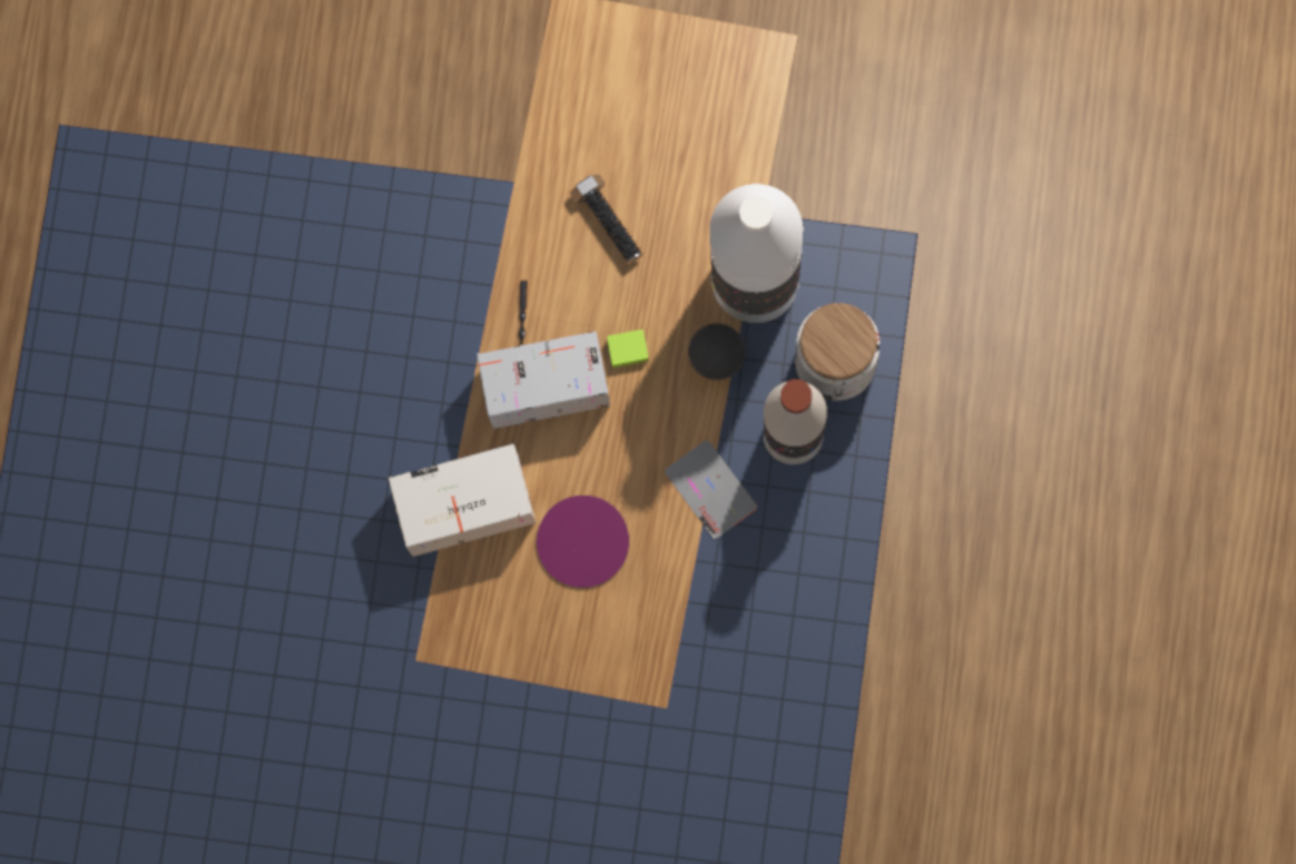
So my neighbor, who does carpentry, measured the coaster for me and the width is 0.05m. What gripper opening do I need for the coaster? 0.05m
